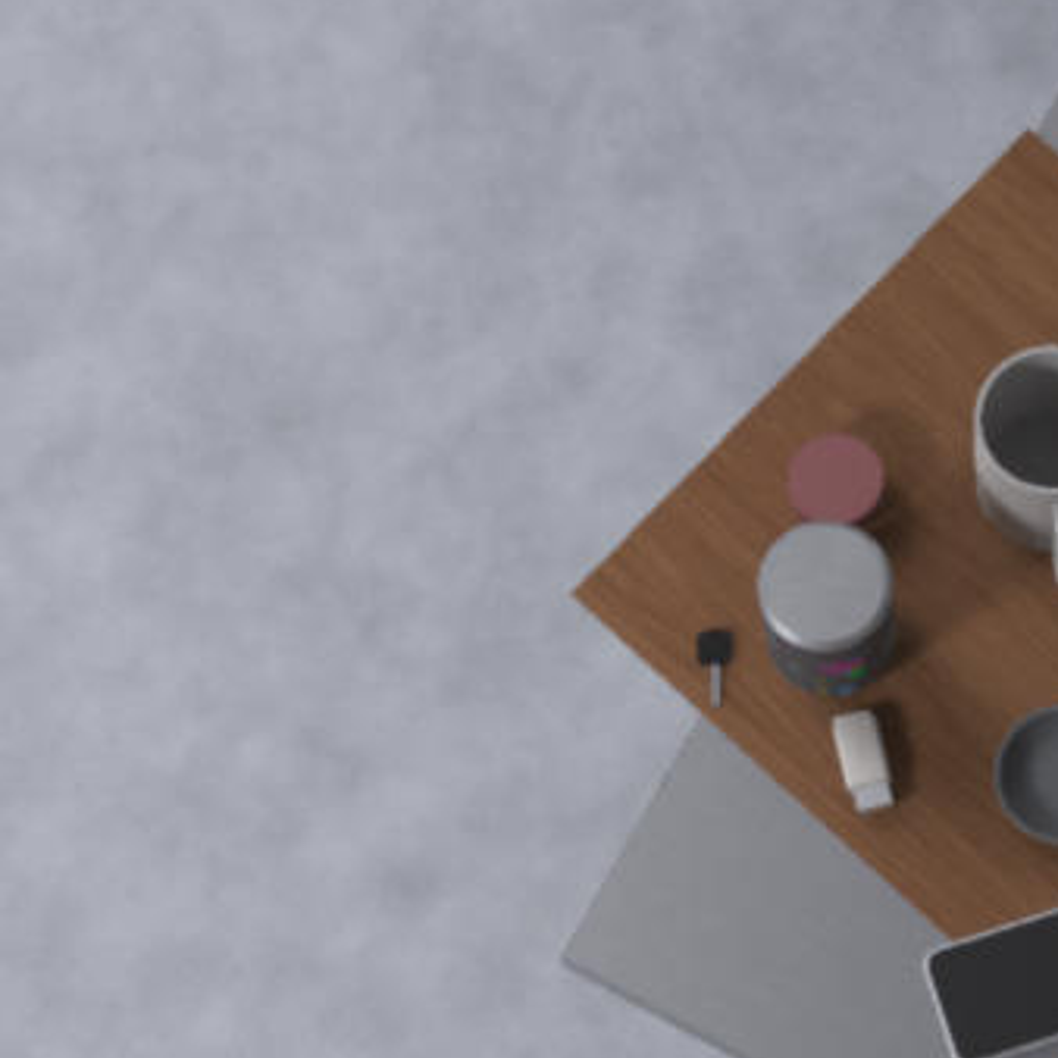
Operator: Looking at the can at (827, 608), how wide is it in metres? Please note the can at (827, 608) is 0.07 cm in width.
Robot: About 0.07 meters, going by the photo. Is 0.07 cm a typo?
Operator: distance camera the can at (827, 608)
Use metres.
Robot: About 2.61 meters.
